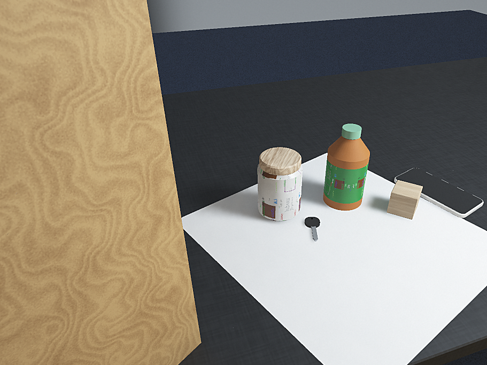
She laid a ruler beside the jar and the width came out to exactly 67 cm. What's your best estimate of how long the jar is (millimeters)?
117 mm.
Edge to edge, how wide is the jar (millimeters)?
67 cm can't be right. It looks like about 67 mm.
